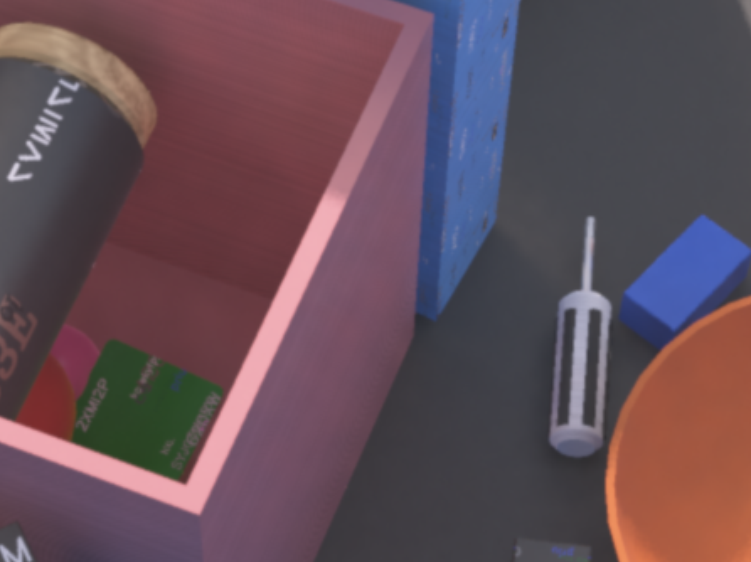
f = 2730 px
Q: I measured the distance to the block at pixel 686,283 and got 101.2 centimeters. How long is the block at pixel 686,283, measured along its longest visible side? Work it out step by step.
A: Depth ≈ 101.2 cm, as given
Endpoints: (637, 332), (732, 237)
Size in pixels = √((732 − 637)² + (332 − 237)²) = 134 px
Real size = depth × size in pixels / focal length = 101.2 × 134 / 2730 = 5.0 cm
